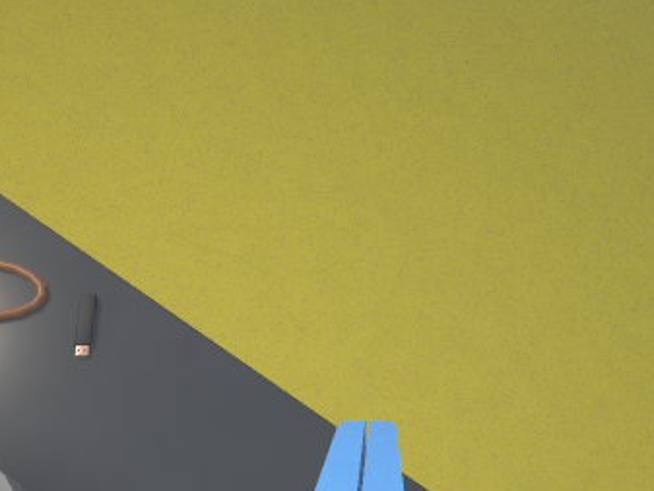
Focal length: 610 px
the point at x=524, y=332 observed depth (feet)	4.4
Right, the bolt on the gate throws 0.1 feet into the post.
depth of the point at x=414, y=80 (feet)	5.6
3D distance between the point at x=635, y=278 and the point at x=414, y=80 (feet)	2.7
